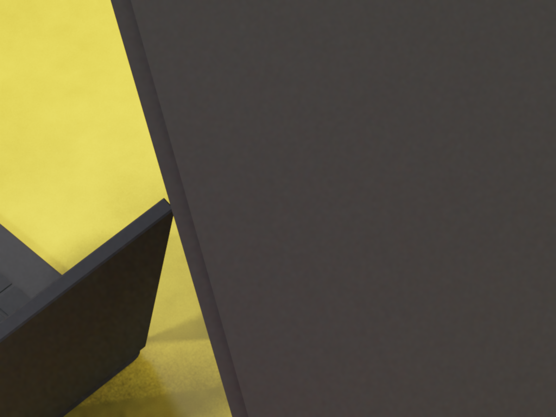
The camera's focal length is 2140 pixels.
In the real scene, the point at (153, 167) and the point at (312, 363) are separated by 60.6 cm, point to point.
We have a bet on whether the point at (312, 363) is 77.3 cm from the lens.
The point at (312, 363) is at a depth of 71.5 cm.
